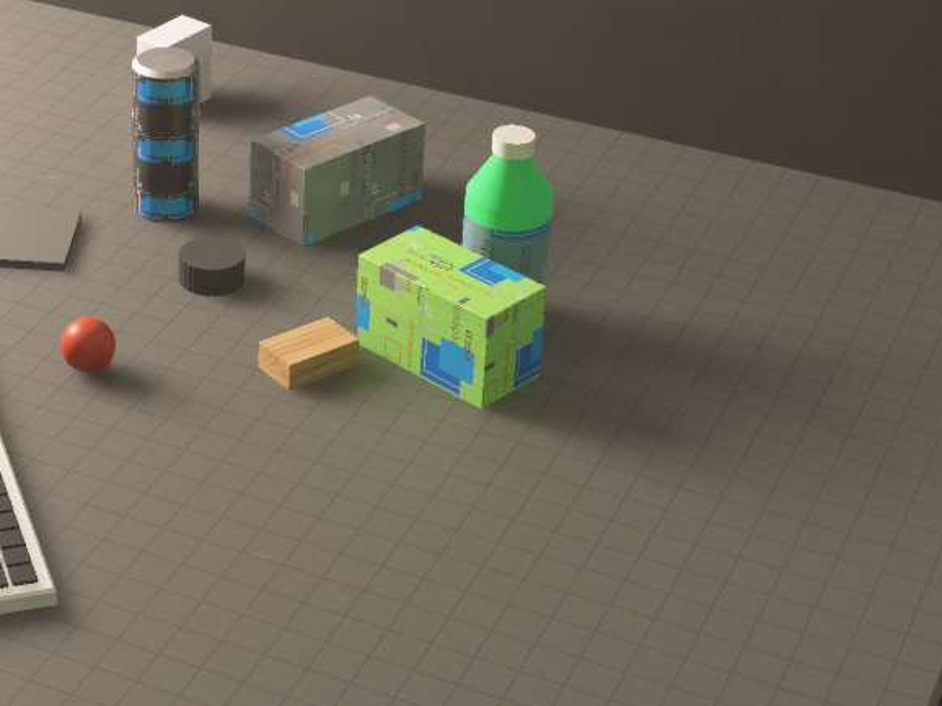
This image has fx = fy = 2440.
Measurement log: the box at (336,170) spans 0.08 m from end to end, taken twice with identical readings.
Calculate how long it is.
0.08 m

